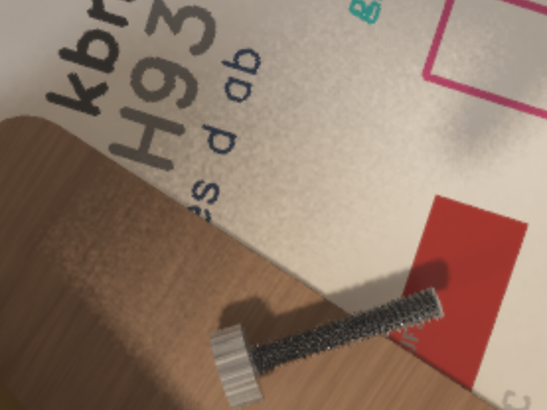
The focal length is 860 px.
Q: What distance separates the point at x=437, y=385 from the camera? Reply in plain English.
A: Roughly 8.7 inches.
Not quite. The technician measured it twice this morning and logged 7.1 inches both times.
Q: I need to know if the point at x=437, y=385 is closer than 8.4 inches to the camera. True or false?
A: True
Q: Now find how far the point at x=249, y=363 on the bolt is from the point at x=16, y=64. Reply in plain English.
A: Straight line: 3 inches.
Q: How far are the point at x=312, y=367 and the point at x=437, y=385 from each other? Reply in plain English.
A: I get 1 inch.
